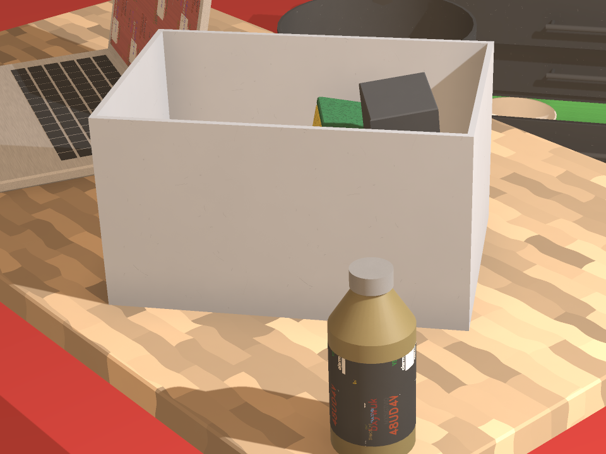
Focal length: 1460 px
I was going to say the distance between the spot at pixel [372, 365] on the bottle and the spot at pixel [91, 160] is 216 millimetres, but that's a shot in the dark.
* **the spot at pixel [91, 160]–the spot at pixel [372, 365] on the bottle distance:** 555 millimetres
